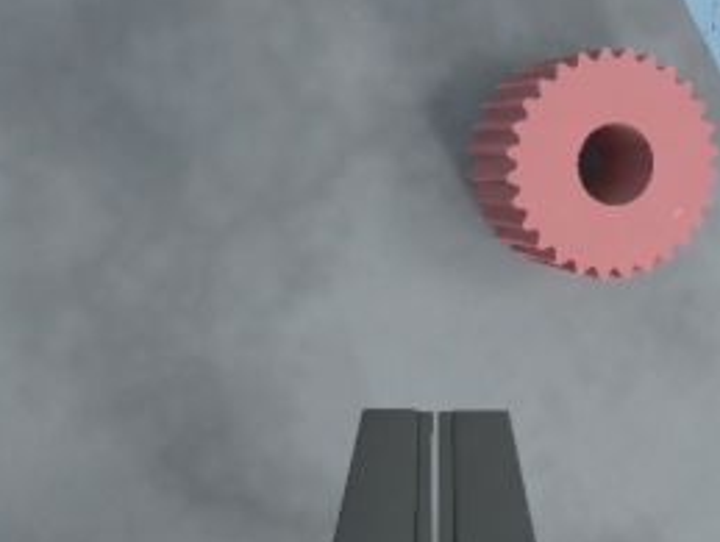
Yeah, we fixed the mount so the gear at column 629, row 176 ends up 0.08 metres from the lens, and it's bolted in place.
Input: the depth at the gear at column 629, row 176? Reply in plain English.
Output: From what you told me, 0.08 metres.
